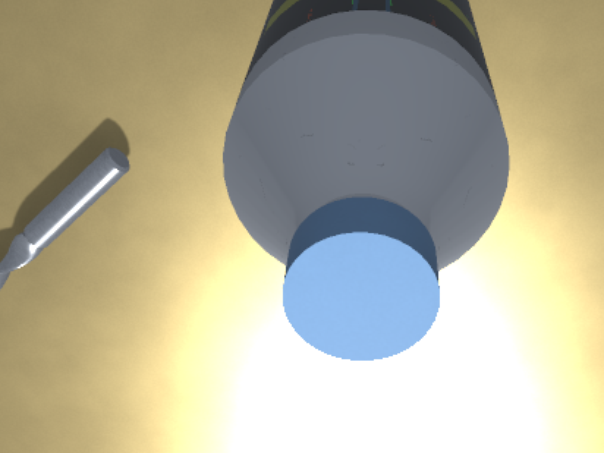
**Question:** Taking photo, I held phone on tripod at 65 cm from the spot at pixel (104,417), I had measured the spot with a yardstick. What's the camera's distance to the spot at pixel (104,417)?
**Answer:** 65 cm from the camera.

